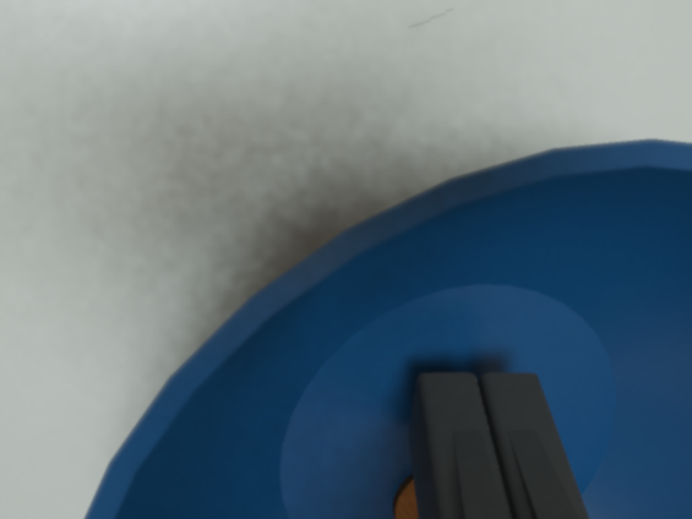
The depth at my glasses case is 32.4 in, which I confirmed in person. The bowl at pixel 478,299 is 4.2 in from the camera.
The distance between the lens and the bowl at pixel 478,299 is 4.2 in.
